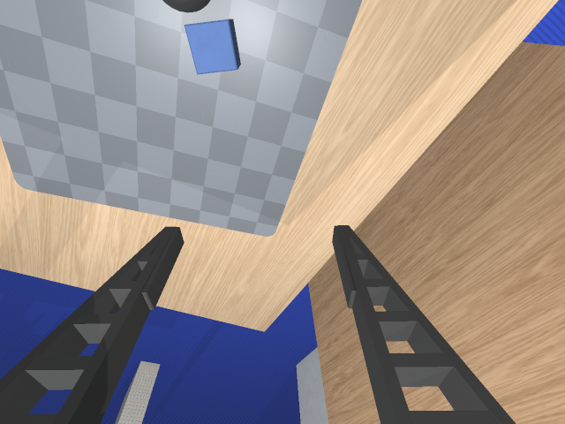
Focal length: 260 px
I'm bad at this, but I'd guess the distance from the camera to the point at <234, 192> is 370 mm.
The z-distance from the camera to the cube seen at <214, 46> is 282 mm.
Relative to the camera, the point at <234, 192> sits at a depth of 445 mm.
